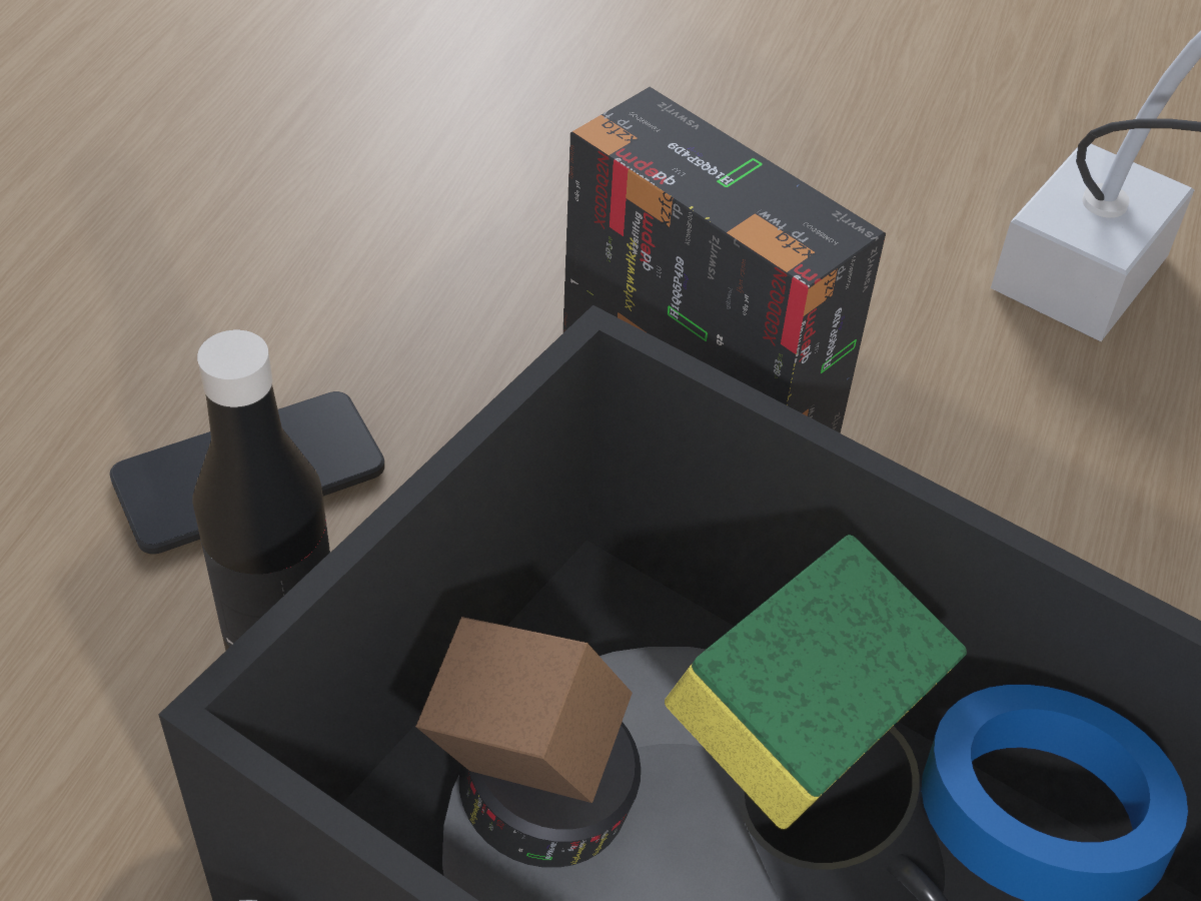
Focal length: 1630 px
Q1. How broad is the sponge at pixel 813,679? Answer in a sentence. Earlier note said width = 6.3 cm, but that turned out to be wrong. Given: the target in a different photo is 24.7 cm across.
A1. Measured across, the sponge at pixel 813,679 comes to 7.3 cm.

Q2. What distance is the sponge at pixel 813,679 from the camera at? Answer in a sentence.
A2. Measured from the camera, the sponge at pixel 813,679 is 67.8 cm away.

